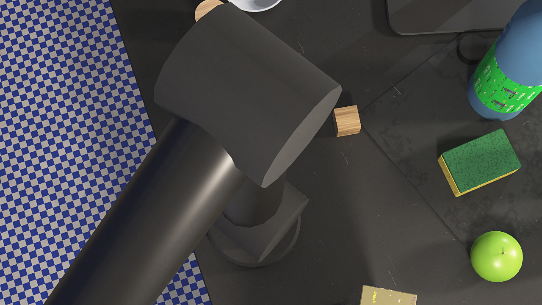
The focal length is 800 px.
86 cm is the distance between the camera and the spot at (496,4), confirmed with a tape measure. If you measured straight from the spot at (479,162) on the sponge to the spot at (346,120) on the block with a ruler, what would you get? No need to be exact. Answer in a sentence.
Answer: As the crow flies, the spot at (479,162) on the sponge to the spot at (346,120) on the block is 14 cm.
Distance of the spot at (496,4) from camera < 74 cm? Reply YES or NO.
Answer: NO
